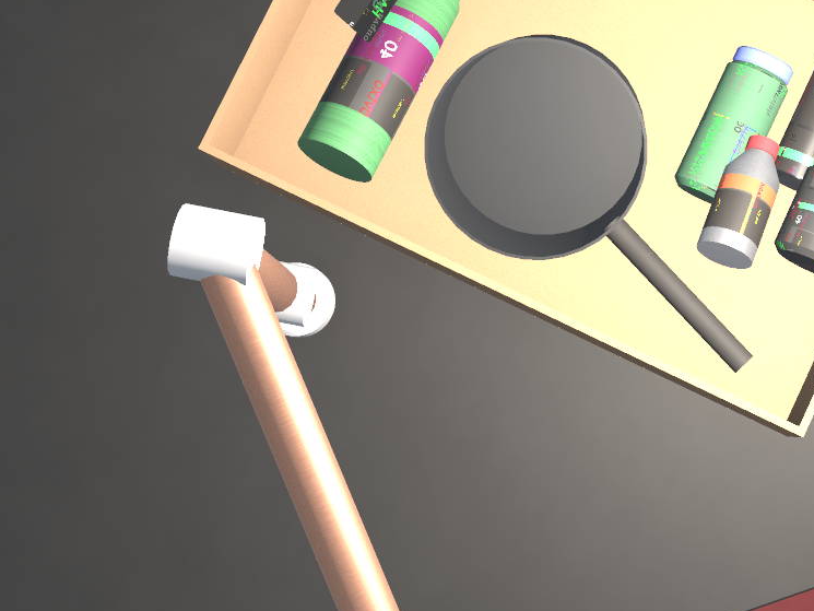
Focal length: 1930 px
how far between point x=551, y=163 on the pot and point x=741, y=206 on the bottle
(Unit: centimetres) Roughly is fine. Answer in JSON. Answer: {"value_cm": 20}
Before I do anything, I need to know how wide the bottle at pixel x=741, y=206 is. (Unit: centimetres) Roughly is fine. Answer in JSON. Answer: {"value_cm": 5}
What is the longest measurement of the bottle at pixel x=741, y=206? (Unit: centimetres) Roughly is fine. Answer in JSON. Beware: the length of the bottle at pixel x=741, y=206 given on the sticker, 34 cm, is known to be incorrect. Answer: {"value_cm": 12}
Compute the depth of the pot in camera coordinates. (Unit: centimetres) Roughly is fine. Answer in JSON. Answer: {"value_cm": 183}
